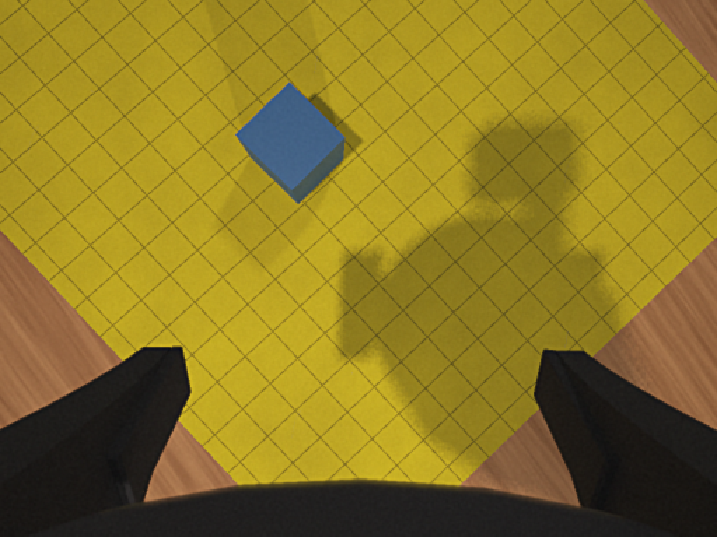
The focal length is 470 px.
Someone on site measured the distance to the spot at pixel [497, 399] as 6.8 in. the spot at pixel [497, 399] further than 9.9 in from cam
no
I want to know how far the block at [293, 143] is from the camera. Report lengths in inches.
5.7 in
